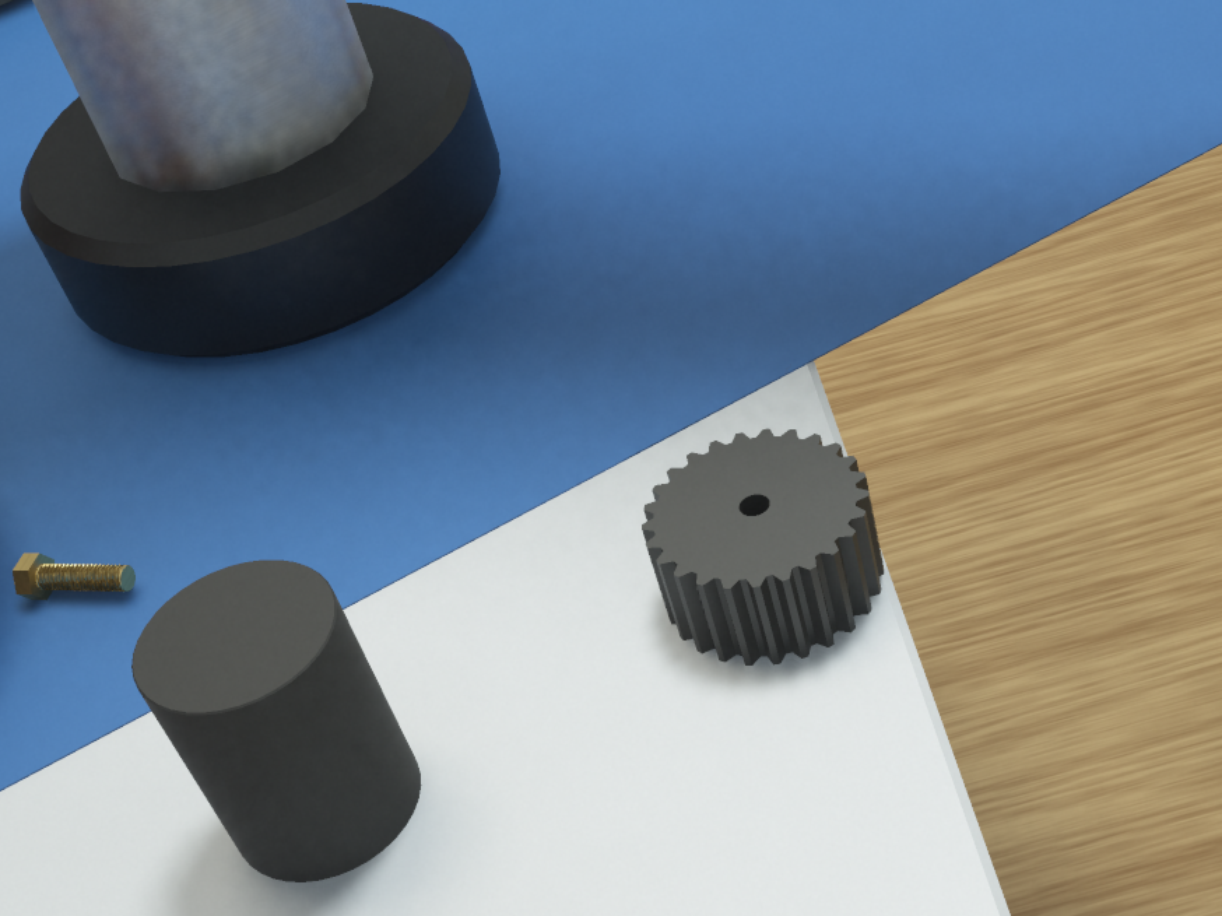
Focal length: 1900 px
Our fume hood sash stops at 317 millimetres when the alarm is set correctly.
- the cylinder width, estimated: 35 millimetres
